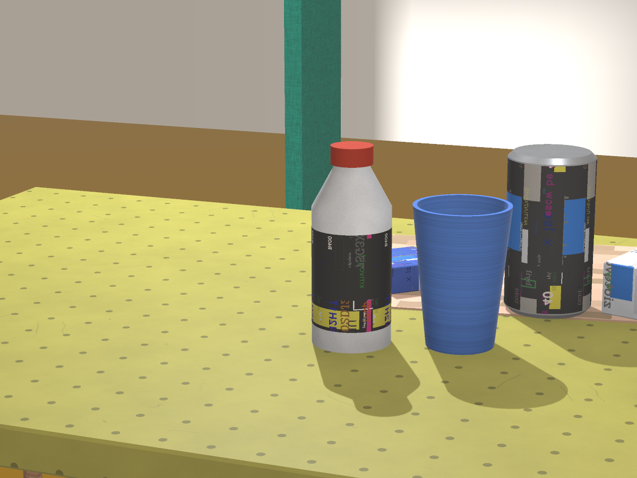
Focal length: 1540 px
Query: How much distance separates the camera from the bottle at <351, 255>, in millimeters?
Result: 1059 millimetres
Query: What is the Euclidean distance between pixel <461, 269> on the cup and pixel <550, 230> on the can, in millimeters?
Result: 110 millimetres
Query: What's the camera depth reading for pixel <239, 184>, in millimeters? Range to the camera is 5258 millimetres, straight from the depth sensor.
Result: 5258 millimetres
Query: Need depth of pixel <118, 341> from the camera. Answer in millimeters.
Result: 1105 millimetres
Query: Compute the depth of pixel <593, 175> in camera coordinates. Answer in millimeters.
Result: 1135 millimetres
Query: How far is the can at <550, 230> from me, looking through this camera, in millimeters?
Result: 1129 millimetres
